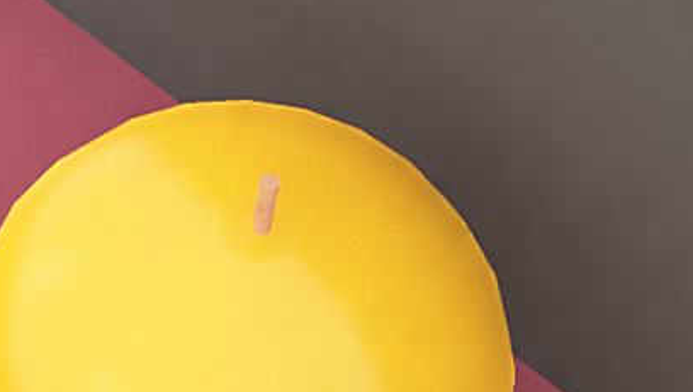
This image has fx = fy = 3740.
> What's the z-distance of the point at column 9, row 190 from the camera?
about 579 mm
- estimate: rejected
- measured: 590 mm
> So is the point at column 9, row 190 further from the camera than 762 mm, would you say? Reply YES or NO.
NO
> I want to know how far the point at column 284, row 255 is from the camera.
about 499 mm
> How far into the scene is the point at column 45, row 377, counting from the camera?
about 499 mm
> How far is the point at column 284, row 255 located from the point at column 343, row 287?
about 9 mm
